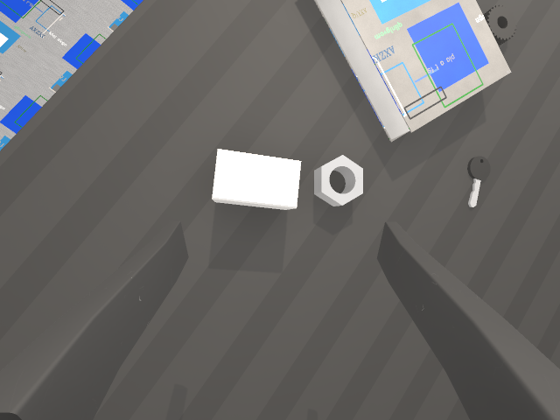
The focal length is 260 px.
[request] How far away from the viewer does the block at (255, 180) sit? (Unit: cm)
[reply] 18.8cm
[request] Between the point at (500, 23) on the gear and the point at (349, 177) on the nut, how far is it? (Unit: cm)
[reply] 25cm
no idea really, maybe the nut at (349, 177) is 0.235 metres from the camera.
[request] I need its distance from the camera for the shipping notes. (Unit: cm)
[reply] 23.7cm
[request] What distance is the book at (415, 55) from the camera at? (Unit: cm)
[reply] 23cm
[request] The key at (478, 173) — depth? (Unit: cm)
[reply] 27.2cm
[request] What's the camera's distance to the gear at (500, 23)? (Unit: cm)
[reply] 28cm
